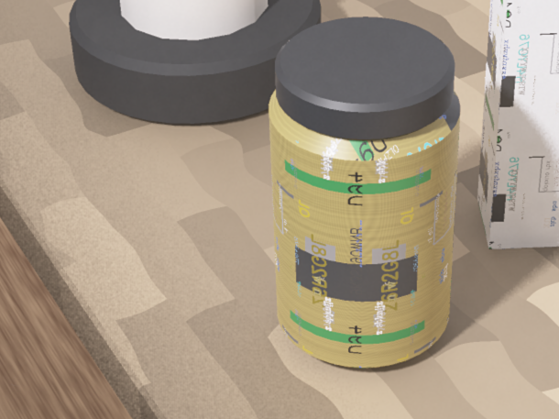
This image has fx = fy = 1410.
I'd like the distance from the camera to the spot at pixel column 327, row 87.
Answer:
0.485 metres
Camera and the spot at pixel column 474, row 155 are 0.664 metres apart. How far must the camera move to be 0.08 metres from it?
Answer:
0.584 metres
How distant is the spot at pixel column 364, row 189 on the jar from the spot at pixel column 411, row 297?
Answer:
0.057 metres
